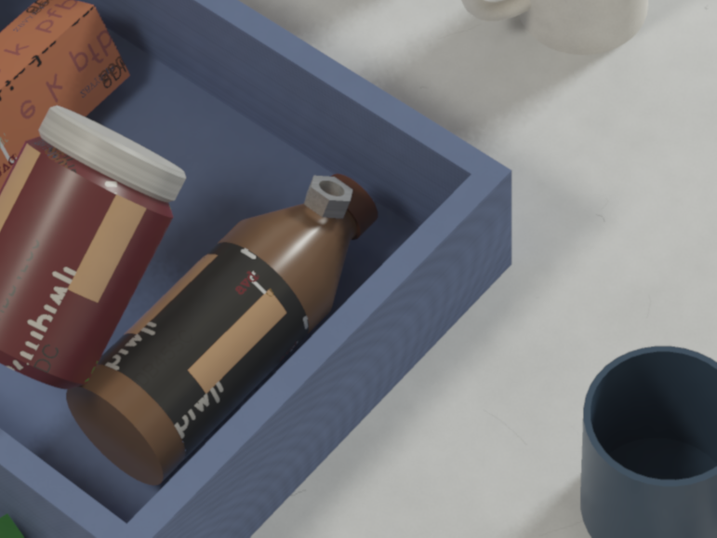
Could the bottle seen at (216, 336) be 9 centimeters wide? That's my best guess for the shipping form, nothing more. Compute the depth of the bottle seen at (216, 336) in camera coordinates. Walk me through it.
Real size ≈ 5.8 cm
Edges: (186, 274), (276, 365)
Size in pixels = √((276 - 186)² + (365 - 274)²) = 128 px
Focal length ≈ 2870 px
Distance from the camera = focal length · real size / size in pixels = 2870 · 5.8 / 128 = 130.0 cm
